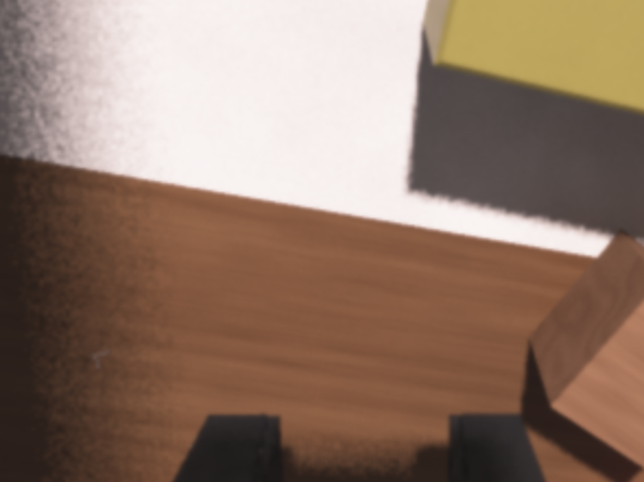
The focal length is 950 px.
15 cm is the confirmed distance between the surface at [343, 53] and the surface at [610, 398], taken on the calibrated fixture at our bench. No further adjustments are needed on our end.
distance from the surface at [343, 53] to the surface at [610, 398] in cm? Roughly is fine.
15 cm

